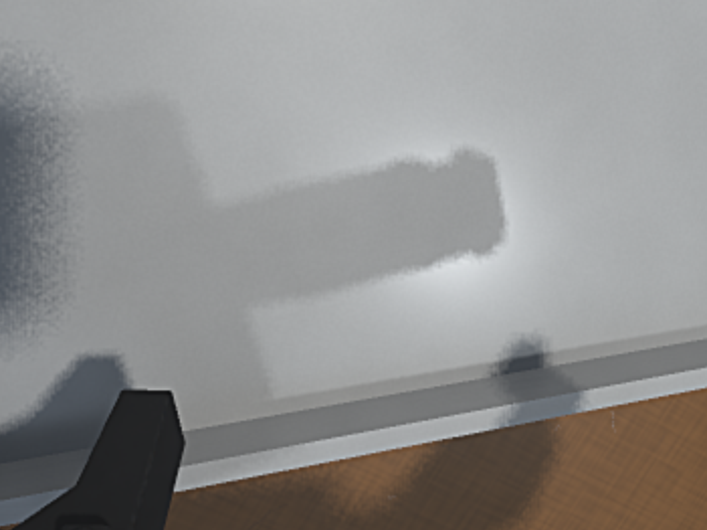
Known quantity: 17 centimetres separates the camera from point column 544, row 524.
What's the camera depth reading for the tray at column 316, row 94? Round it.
13 centimetres
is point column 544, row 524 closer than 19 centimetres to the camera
Yes
